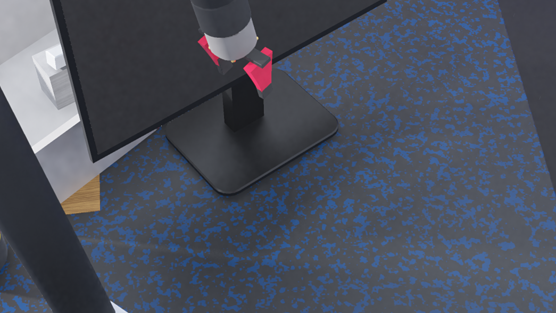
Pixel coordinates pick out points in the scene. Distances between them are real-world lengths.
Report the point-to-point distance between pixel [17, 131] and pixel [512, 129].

856 mm.

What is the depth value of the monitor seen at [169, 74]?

1157 mm.

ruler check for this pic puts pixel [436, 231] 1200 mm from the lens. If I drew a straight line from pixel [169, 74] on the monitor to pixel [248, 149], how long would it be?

206 mm.

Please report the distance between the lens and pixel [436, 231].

1200 mm.

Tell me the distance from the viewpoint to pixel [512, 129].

1315 mm.

